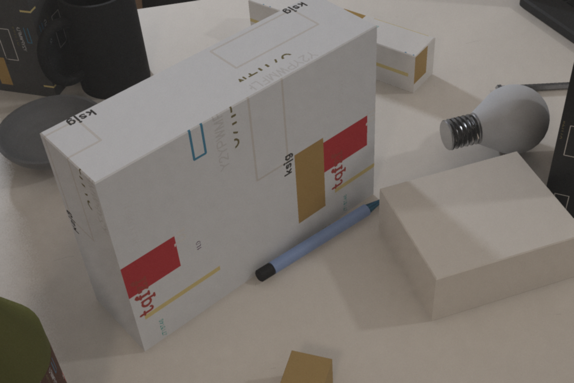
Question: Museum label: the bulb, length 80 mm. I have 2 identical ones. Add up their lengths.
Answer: 160 mm

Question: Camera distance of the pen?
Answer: 602 mm

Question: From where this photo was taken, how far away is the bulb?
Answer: 637 mm

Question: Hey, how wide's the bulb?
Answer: 48 mm

